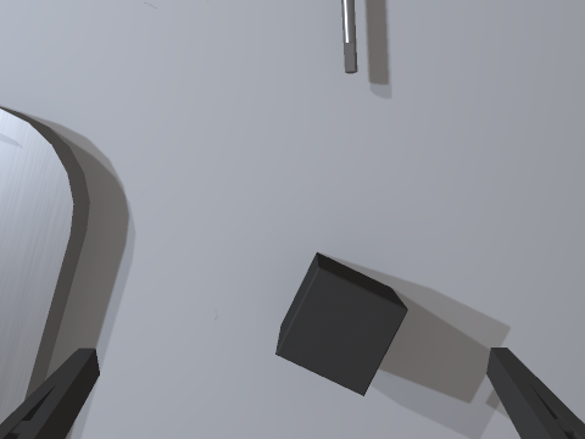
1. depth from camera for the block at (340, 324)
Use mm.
Depth: 157 mm.
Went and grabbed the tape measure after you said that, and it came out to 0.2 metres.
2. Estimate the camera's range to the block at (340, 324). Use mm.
That's 200 mm.
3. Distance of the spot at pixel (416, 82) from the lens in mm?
That's 231 mm.
